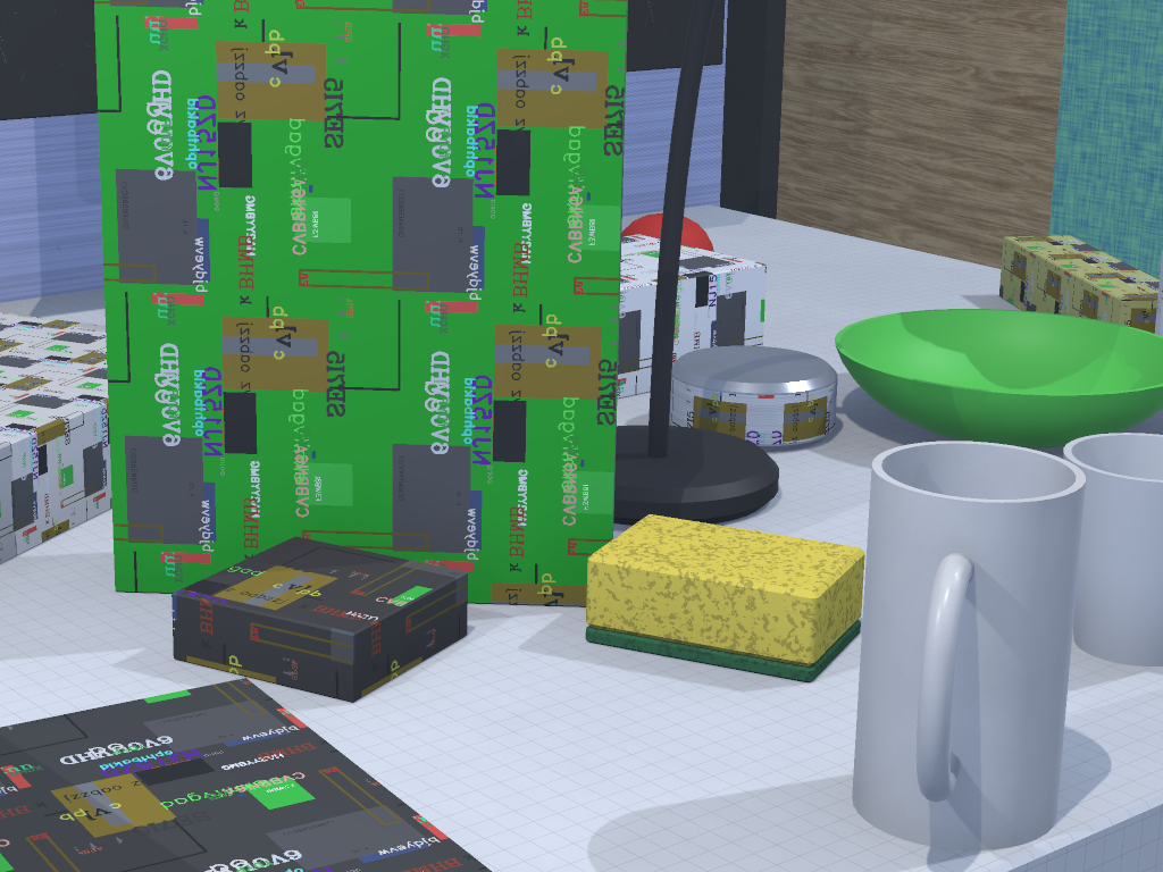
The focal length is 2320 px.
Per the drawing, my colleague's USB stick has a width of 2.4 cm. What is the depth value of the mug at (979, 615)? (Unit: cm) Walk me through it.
True size ~ 6.5 cm
Opposite edges: (861, 639), (1070, 652)
Apparent size = sqrt((1070 - 861)**2 + (652 - 639)**2) = 209 px
Depth = focal length * true size / apparent size = 2320 * 6.5 / 209 = 72.2 cm
